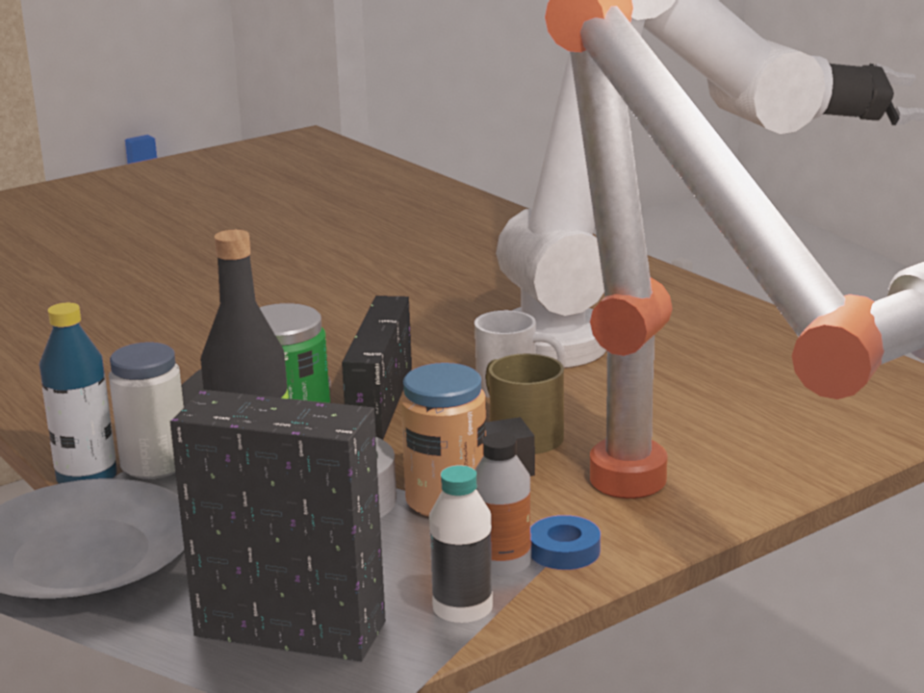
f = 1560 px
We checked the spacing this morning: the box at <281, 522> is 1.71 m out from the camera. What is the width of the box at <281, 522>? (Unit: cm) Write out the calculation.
Depth = 171.0 cm, as given
Opposite edges: (182, 530), (379, 520)
Size in pixels = sqrt((379 - 182)**2 + (530 - 520)**2) = 197 px
Physical size = depth * size in pixels / focal length = 171.0 * 197 / 1560 = 21.6 cm
